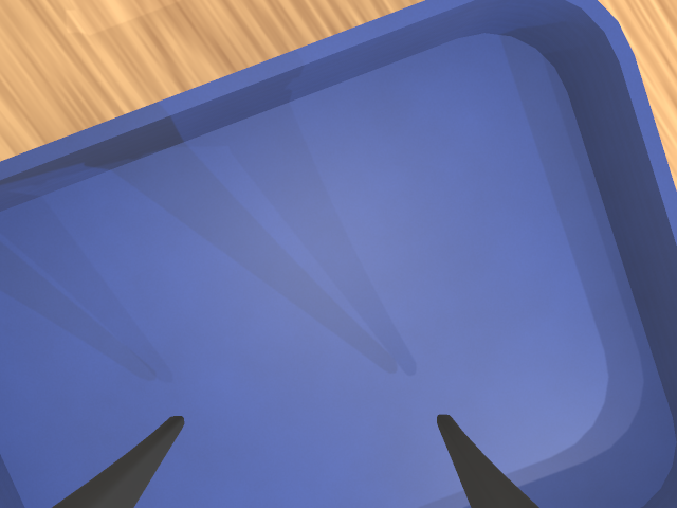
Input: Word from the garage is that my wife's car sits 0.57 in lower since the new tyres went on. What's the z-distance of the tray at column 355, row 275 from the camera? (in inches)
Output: 6.1 in from the camera.
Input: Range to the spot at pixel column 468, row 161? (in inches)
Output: It's roughly 6 in from the lens.
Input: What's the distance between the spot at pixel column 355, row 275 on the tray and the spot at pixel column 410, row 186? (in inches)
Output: Roughly 1.6 in.
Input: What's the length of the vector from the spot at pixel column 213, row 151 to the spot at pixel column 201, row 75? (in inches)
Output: I get 1.2 in.
